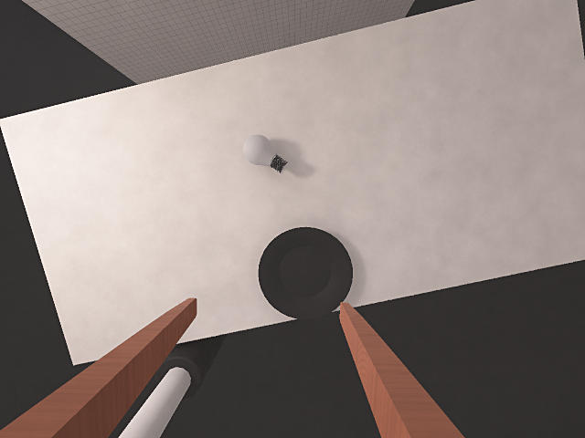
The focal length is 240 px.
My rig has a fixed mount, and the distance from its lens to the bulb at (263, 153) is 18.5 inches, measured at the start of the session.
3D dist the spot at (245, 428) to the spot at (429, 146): 70 inches
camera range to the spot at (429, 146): 20.3 inches
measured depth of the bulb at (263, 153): 18.5 inches
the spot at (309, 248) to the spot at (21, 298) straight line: 74.1 inches
